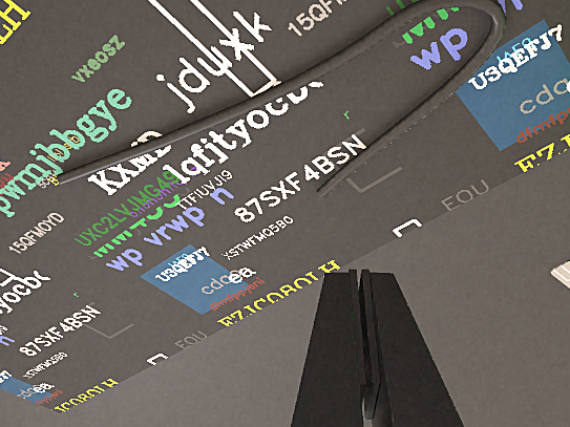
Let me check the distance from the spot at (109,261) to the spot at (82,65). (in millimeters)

128

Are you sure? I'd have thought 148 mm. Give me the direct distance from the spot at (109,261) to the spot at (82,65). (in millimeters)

128

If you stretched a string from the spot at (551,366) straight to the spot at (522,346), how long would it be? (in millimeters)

39

